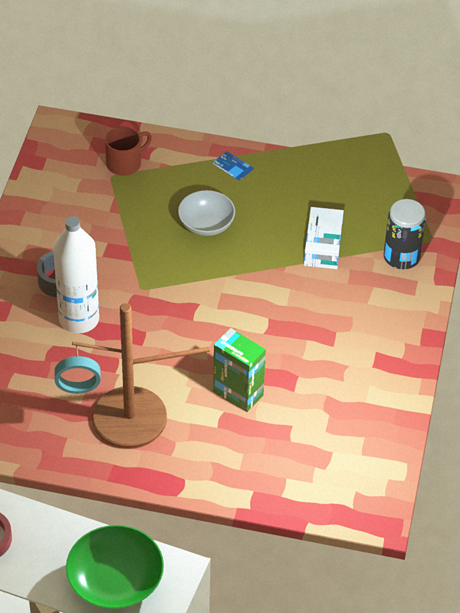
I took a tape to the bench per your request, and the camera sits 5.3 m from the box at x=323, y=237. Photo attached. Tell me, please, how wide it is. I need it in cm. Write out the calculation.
Depth ≈ 530.0 cm, as given
Endpoints: (307, 236), (340, 239)
Apparent size = √((340 − 307)² + (239 − 236)²) = 33 px
Focal length ≈ 1870 px
Real size = depth × apparent size / focal length = 530.0 × 33 / 1870 = 9.4 cm
